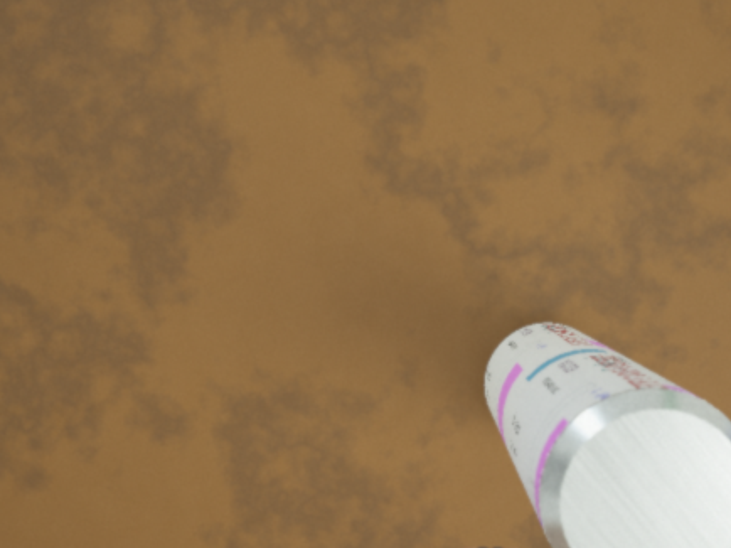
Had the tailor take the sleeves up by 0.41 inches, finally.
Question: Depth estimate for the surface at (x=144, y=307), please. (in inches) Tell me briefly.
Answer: 11.4 inches or so.

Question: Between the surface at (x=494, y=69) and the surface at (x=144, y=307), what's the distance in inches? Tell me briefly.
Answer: Estimated: 7 inches.

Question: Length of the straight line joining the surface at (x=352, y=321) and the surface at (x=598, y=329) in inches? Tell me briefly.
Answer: About 4.2 inches, straight-line.

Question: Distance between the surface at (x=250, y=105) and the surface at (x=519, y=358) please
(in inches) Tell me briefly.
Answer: ~6 inches

